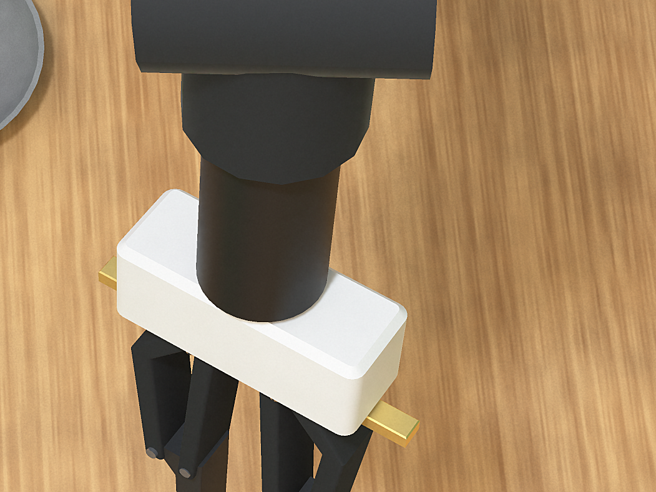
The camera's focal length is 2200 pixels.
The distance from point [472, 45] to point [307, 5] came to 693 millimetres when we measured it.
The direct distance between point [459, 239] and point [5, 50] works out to 295 millimetres.
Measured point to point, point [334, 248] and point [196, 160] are 99 millimetres apart.
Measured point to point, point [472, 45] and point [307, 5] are 693 millimetres apart.
